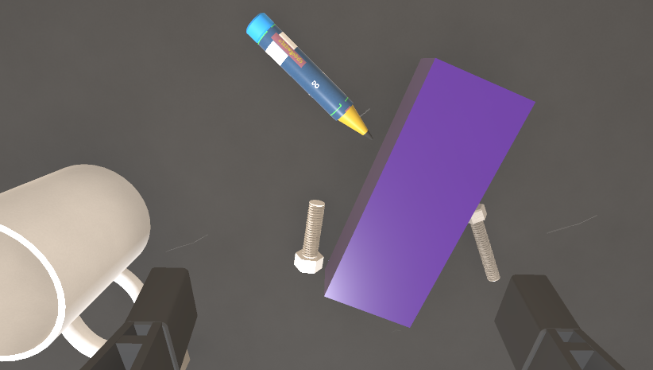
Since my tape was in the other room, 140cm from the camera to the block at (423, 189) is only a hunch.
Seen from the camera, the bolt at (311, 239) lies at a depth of 24.5cm.
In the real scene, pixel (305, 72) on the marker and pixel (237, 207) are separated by 9.4cm, point to point.
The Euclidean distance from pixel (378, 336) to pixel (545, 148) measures 16.2cm.
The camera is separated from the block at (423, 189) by 21.4cm.
